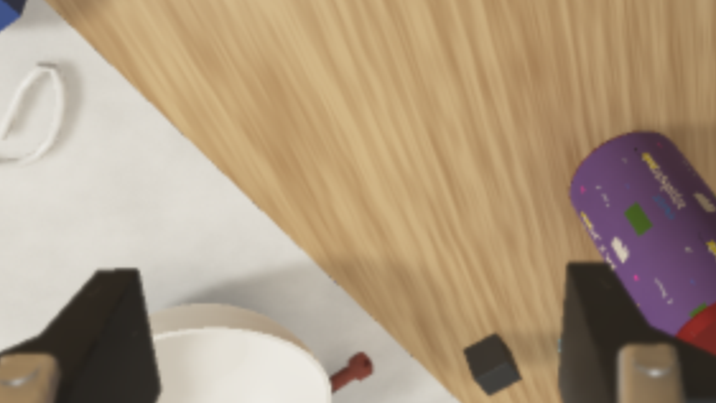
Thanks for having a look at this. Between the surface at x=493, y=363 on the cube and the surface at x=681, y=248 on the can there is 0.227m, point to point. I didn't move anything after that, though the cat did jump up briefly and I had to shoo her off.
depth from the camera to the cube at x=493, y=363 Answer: 0.623m
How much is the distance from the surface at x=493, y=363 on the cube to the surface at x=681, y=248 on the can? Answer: 0.227m
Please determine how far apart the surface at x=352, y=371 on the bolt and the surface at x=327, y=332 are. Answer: 0.038m
